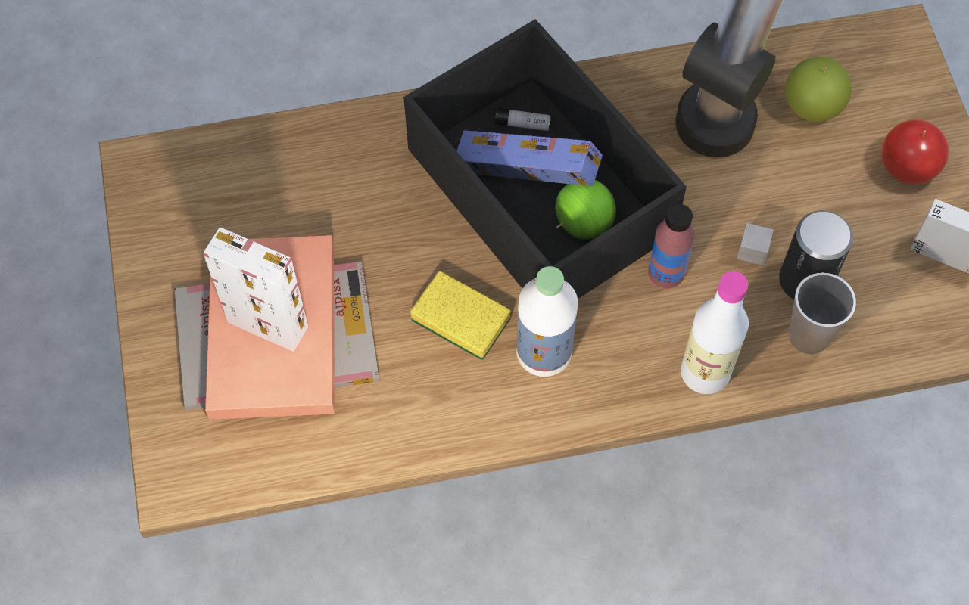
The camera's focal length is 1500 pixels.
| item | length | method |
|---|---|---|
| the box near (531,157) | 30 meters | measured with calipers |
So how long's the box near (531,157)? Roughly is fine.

It looks closer to 0.2 meters, so I'd double-check that 30 meters.

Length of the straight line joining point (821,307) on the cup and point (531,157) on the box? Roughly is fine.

0.4 meters

